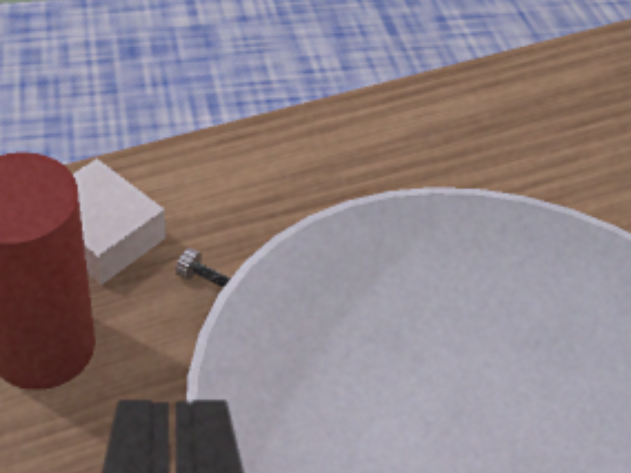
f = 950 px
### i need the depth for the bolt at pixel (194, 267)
The bolt at pixel (194, 267) sits 372 mm from the camera.

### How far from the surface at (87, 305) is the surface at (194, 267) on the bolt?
As the crow flies, the surface at (194, 267) on the bolt to the surface at (87, 305) is 56 mm.

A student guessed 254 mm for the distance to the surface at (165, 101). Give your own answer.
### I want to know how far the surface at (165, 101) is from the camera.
Seen from the camera, the surface at (165, 101) lies at a depth of 448 mm.

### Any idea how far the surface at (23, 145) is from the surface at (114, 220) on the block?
Measured point to point, the surface at (114, 220) on the block and the surface at (23, 145) are 81 mm apart.

